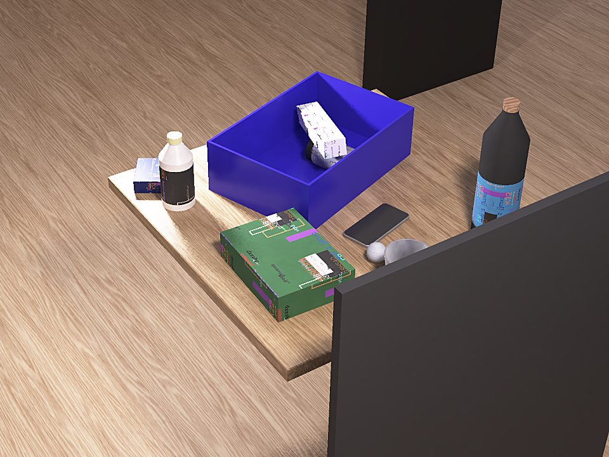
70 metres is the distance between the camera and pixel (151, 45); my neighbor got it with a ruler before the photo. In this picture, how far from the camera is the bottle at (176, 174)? I'd say 2.21 metres.
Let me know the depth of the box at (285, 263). It's about 2.03 metres away.
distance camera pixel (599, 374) Its depth is about 2.21 metres.
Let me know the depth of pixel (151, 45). 70 metres can't be right. It looks like about 4.38 metres.
